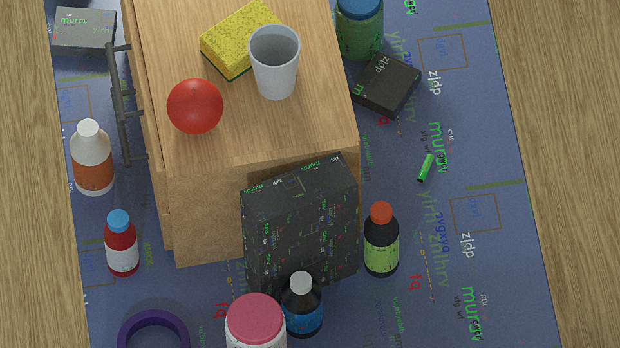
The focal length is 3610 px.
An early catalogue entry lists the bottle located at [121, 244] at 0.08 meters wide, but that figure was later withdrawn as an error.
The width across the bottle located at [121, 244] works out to 0.04 meters.
